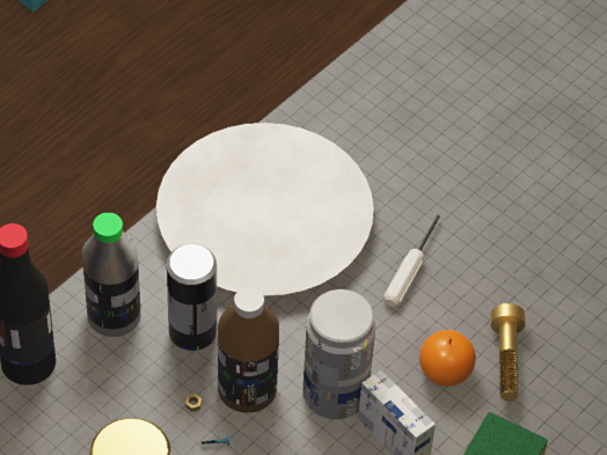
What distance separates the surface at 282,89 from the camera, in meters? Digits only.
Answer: 3.35
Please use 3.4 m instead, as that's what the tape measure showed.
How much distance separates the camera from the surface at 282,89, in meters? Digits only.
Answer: 3.4
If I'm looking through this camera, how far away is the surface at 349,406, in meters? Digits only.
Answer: 2.28
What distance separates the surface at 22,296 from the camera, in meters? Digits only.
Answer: 2.2
